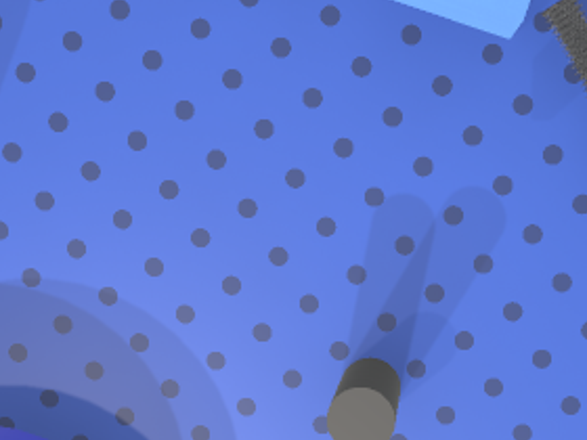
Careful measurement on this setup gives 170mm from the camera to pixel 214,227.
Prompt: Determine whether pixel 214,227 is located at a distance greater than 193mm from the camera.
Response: no

